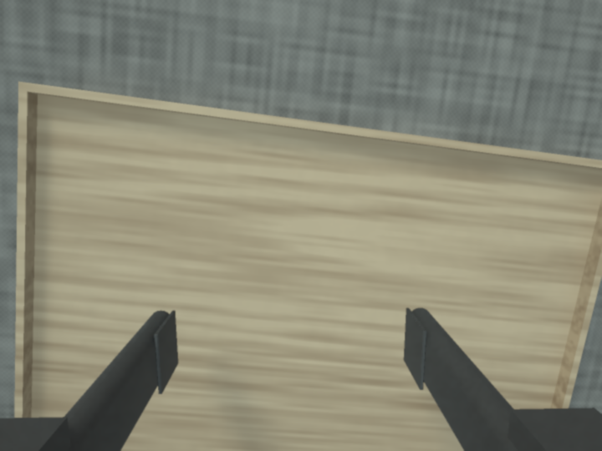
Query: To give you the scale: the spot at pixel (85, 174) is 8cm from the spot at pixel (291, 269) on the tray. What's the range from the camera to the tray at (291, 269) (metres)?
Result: 0.148
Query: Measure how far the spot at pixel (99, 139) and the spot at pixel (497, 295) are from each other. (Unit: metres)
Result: 0.159
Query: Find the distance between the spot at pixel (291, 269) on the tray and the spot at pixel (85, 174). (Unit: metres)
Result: 0.08
